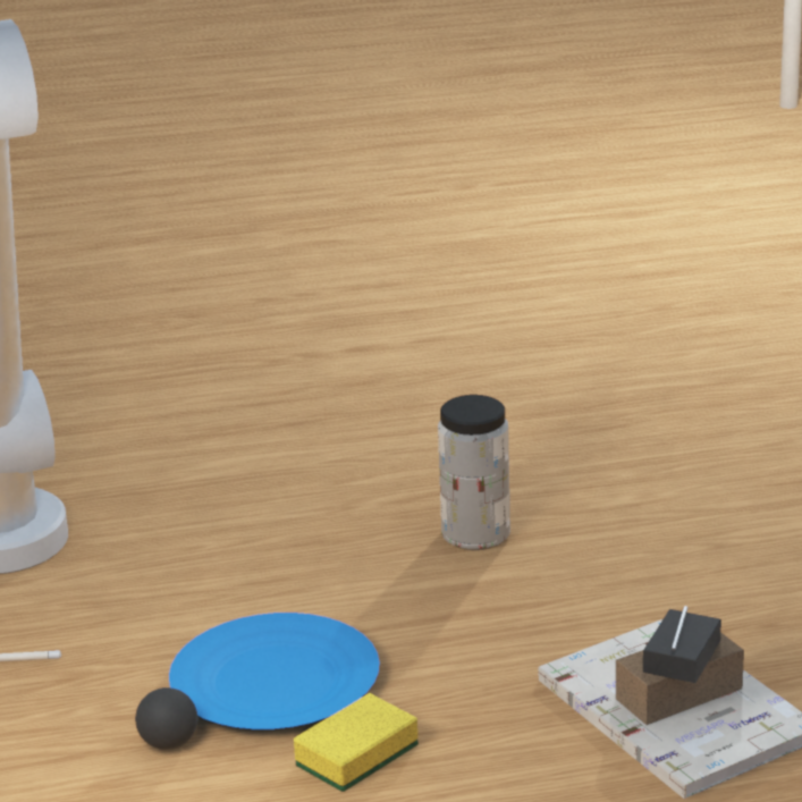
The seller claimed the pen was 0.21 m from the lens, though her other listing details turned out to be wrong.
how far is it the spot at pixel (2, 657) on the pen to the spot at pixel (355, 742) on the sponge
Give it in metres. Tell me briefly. Looks like 0.4 m.
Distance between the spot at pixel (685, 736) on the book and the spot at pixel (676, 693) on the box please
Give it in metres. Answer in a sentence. That's roughly 0.04 m.
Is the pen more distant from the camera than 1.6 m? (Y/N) Y
